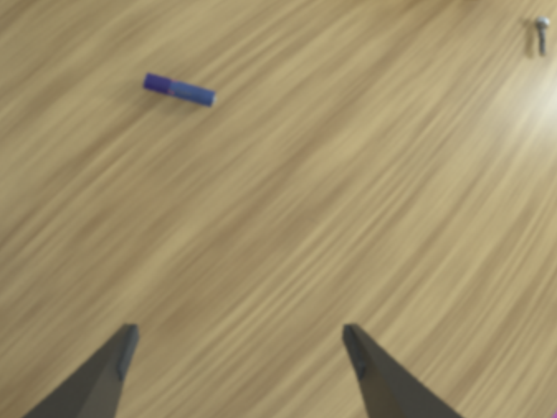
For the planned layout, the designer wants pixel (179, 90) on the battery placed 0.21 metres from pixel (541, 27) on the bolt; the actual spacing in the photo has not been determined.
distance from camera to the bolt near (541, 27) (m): 0.322
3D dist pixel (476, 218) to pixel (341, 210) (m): 0.12
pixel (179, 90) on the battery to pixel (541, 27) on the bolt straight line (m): 0.36
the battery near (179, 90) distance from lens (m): 0.226
